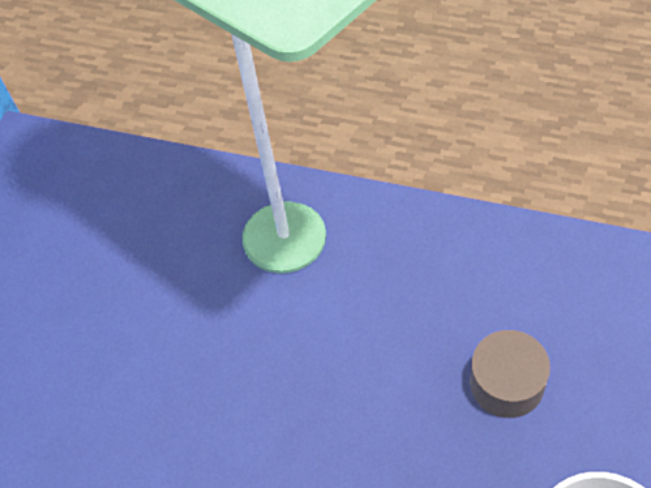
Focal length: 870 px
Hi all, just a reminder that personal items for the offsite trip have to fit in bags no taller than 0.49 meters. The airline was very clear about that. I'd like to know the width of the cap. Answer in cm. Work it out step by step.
Distance from the camera ~ 57.9 cm
Edges: (471, 369), (547, 378)
Size in the image = sqrt((547 - 471)**2 + (378 - 369)**2) = 77 px
Actual size = distance from the camera * size in the image / focal length = 57.9 * 77 / 870 = 5.1 cm
